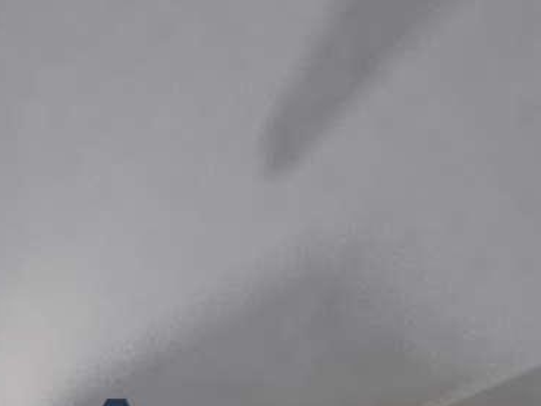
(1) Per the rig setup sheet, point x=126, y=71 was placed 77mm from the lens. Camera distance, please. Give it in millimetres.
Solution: 77
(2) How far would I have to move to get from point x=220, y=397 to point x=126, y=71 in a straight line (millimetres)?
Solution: 87
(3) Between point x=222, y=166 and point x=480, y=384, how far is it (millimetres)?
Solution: 83
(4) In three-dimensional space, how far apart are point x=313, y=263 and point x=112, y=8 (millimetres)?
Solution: 54
